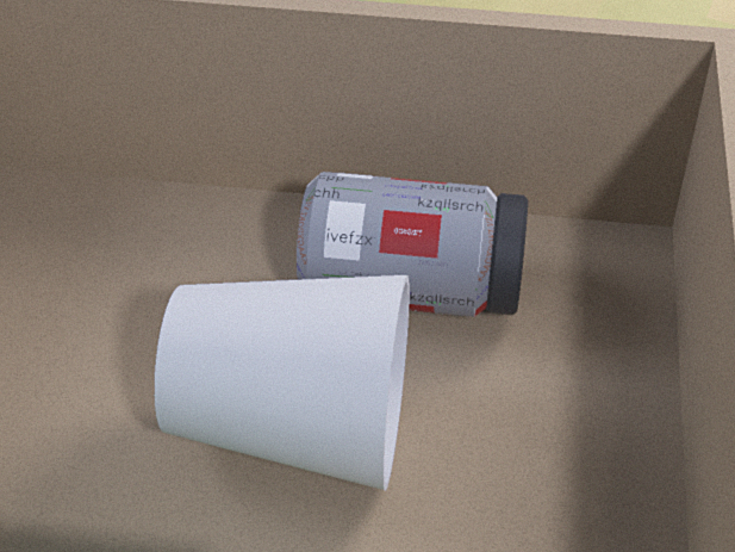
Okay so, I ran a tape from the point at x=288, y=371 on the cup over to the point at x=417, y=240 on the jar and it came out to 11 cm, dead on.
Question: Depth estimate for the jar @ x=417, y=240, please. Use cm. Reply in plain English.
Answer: In camera coordinates, the jar @ x=417, y=240 has a depth of 57.1 cm.

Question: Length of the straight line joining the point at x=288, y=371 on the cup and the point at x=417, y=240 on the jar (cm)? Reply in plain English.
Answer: As the crow flies, the point at x=288, y=371 on the cup to the point at x=417, y=240 on the jar is 11 cm.

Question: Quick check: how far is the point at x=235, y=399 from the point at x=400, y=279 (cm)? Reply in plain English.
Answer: The direct distance between the point at x=235, y=399 and the point at x=400, y=279 works out to 8.1 cm.

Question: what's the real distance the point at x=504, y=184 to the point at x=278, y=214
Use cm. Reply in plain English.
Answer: In the real scene, the point at x=504, y=184 and the point at x=278, y=214 are separated by 11.7 cm, point to point.

